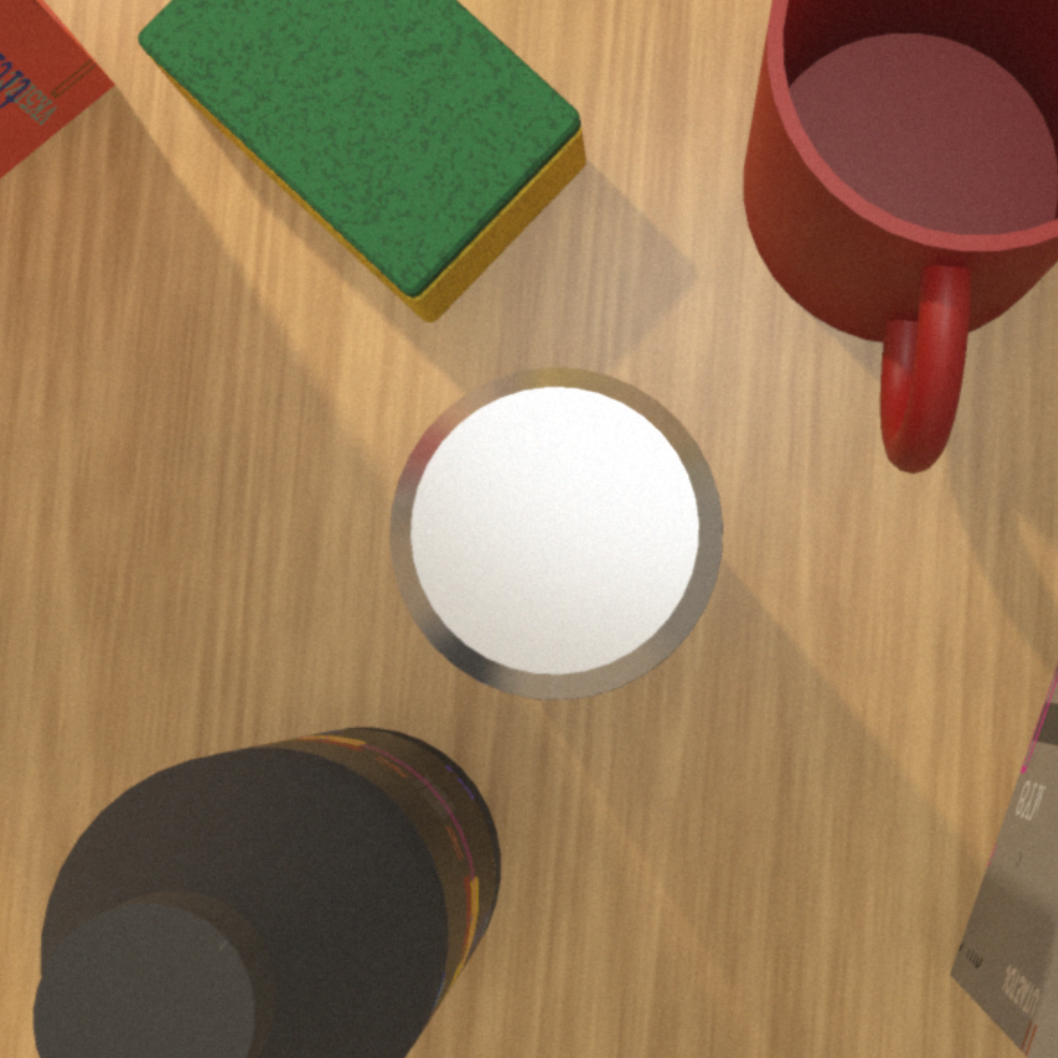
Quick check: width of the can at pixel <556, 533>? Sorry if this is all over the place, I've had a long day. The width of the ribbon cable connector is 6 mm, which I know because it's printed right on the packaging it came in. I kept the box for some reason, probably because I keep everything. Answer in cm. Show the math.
Depth ~ 26.1 cm
Edge pixels: (407, 608), (704, 459)
Apparent span = sqrt((704 - 407)**2 + (608 - 459)**2) = 332 px
Focal length ~ 1660 px
True span = depth * apparent span / focal length = 26.1 * 332 / 1660 = 5.2 cm
